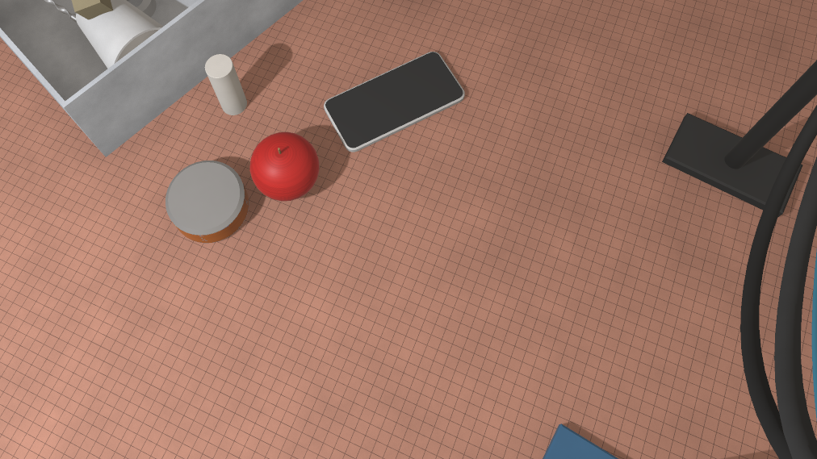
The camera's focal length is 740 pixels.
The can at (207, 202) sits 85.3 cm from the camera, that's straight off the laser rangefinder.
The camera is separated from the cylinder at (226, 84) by 87.7 cm.
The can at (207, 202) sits 85.3 cm from the camera.
